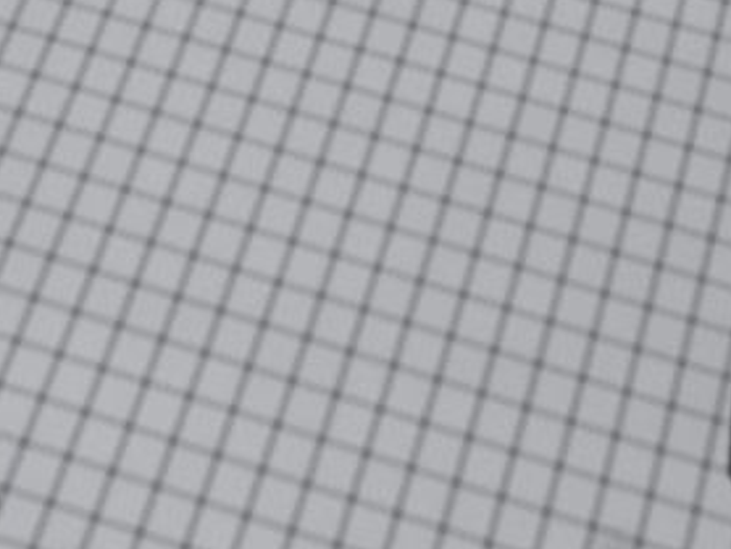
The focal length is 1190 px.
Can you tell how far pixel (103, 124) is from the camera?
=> ~24.4 cm
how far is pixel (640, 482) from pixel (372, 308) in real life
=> ~6.1 cm
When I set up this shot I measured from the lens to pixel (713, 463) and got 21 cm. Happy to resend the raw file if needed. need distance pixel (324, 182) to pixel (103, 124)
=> ~4.3 cm
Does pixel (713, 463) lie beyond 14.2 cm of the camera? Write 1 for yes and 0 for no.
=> 1
